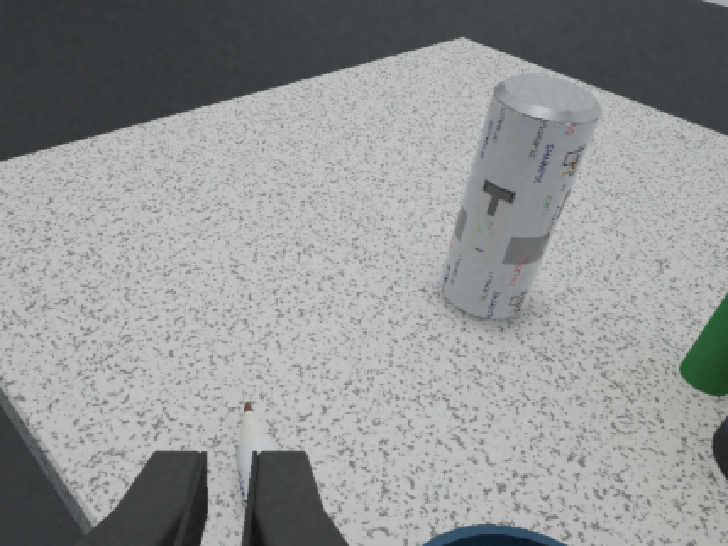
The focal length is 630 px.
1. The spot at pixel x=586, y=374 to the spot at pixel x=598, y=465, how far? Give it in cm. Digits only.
6.1
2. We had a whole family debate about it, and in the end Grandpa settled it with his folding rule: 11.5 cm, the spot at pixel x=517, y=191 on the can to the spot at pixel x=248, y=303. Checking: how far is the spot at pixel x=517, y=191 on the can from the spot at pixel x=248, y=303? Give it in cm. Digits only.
11.5
